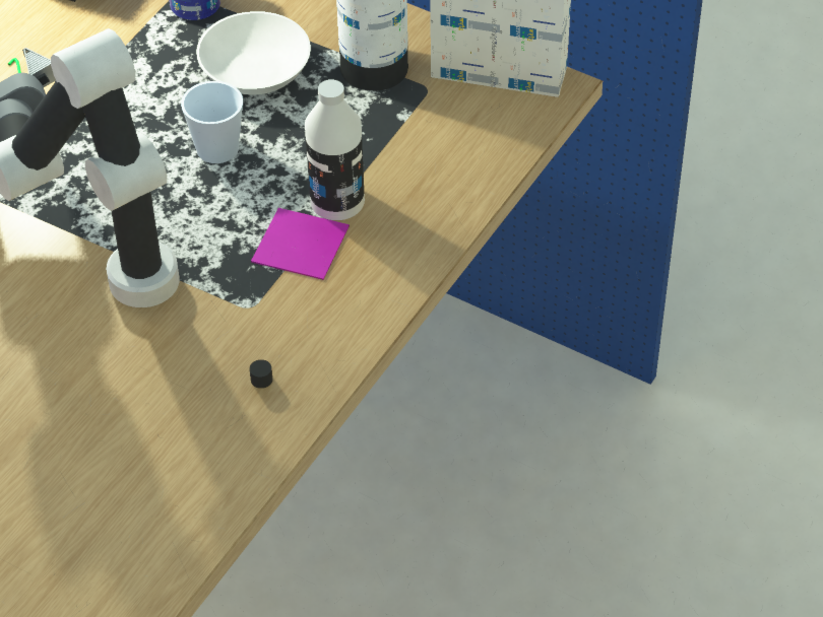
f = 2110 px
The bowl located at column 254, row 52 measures 0.14m across.
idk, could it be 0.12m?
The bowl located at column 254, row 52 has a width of 0.14m.
